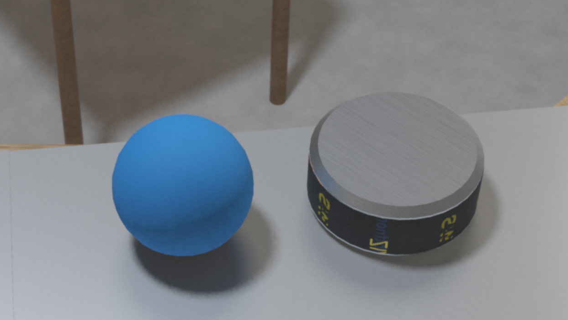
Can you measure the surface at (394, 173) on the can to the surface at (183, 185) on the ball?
0.11 meters

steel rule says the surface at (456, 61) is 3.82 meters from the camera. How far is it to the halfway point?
1.91 meters

